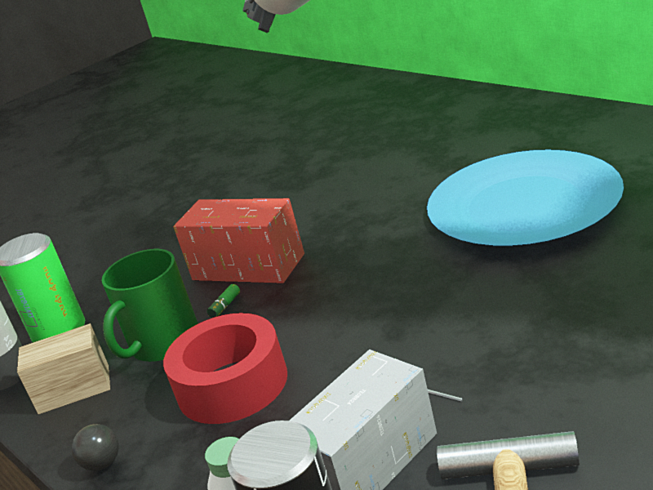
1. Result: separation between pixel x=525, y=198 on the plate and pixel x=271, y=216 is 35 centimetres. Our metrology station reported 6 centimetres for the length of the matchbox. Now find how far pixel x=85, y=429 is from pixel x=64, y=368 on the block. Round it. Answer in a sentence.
Taking depth into account, pixel x=64, y=368 on the block and pixel x=85, y=429 are 13 centimetres apart.
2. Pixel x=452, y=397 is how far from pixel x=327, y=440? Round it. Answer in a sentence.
The distance from pixel x=327, y=440 to pixel x=452, y=397 is 19 centimetres.
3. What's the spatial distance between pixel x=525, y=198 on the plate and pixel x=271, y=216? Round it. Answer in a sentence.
Pixel x=525, y=198 on the plate and pixel x=271, y=216 are 35 centimetres apart.
